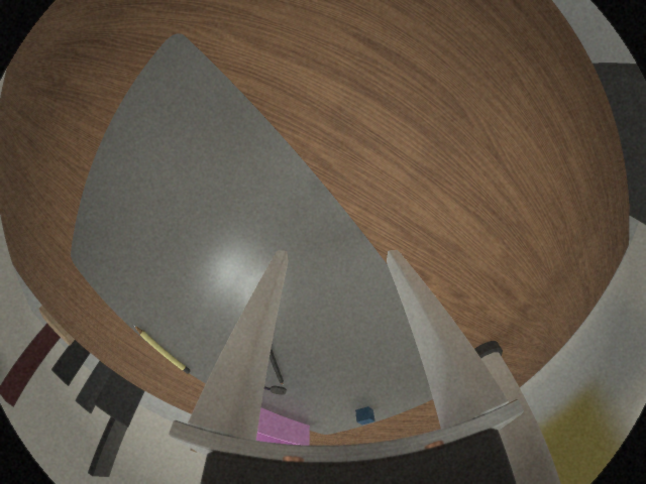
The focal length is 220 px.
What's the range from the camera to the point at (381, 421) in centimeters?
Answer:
40.2
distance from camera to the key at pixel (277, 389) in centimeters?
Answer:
30.4
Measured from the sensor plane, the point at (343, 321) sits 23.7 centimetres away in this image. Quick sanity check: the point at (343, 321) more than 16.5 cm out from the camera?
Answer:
yes
